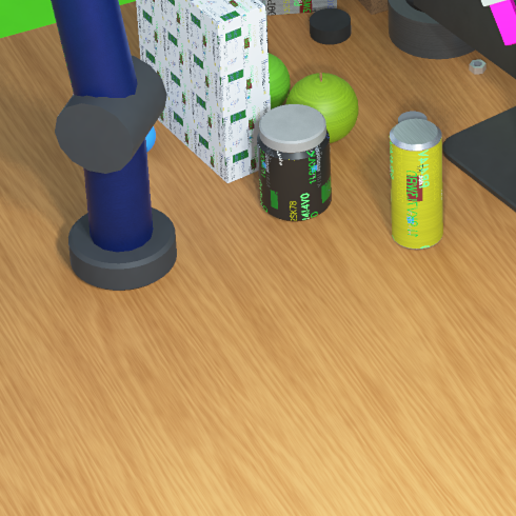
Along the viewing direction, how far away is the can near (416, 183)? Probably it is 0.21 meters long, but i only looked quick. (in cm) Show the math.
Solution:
Actual size ≈ 13.9 cm
Opposite edges: (415, 119), (417, 248)
Size in pixels = √((417 - 415)² + (248 - 119)²) = 129 px
Focal length ≈ 3260 px
Distance = focal length × actual size / size in pixels = 3260 × 13.9 / 129 = 351.3 cm
